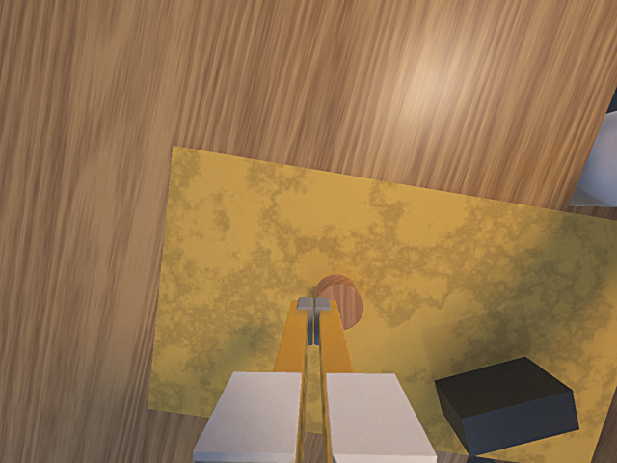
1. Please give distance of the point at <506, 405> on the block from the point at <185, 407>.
roughly 28.5 cm
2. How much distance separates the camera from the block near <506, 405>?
roughly 20.1 cm
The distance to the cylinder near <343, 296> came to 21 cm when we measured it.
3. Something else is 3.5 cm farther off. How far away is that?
24.5 cm
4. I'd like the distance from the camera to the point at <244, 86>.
roughly 22.2 cm
